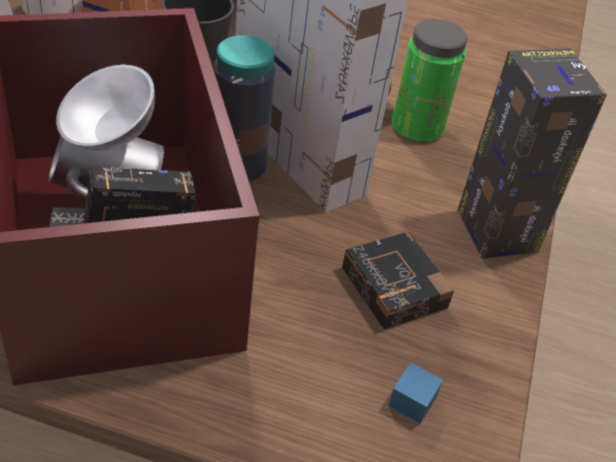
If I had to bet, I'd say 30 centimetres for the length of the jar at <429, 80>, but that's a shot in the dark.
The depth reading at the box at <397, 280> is 80.6 centimetres.
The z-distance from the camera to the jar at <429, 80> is 93.9 centimetres.
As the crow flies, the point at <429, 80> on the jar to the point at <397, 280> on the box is 25.7 centimetres.
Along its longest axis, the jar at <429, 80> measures 14.1 centimetres.
